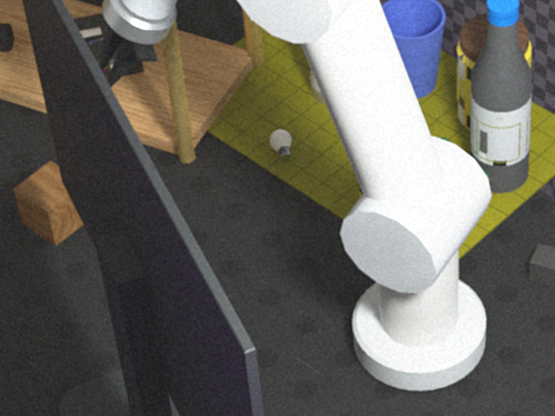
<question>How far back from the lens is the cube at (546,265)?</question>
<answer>6.1 ft.</answer>
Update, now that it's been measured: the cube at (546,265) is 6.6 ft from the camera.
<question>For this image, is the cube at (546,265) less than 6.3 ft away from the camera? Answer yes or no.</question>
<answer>No.</answer>
